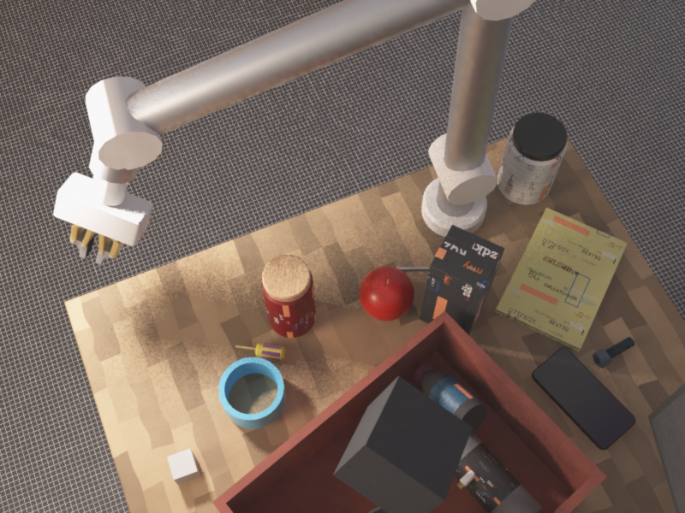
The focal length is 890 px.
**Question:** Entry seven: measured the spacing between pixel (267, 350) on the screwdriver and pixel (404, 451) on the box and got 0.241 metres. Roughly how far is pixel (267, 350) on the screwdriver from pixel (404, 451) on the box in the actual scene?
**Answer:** 0.241 metres

